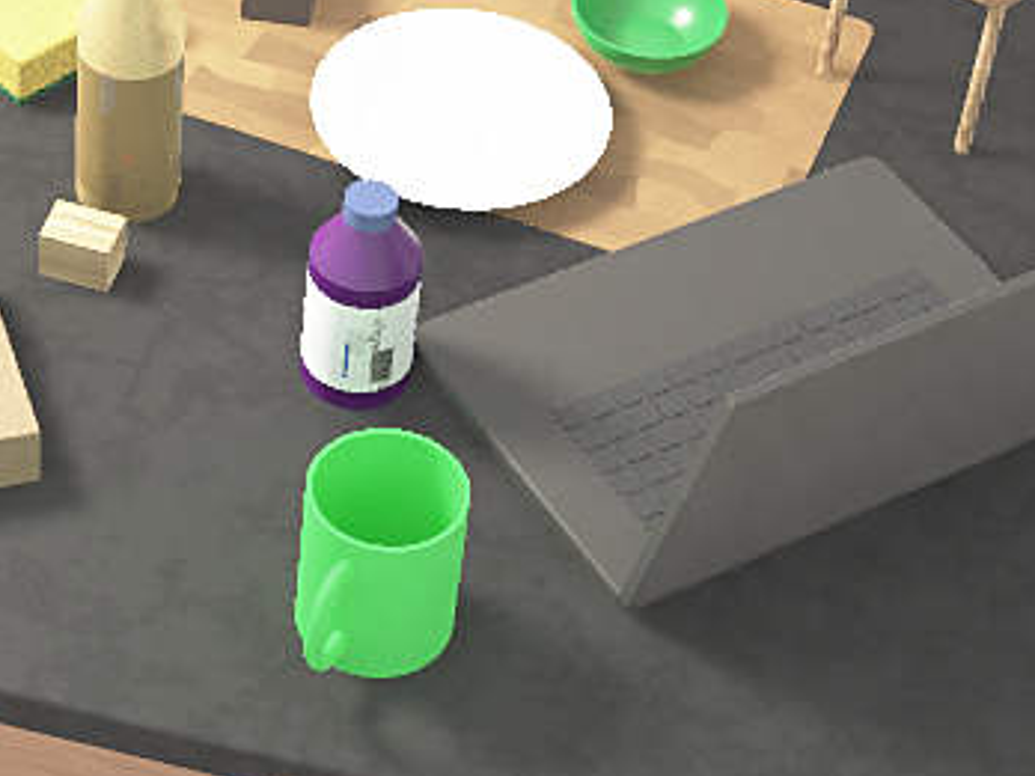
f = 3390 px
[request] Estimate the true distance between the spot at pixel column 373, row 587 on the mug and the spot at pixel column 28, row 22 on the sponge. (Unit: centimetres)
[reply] 52
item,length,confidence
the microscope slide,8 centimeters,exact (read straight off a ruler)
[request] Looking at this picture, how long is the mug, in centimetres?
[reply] 13
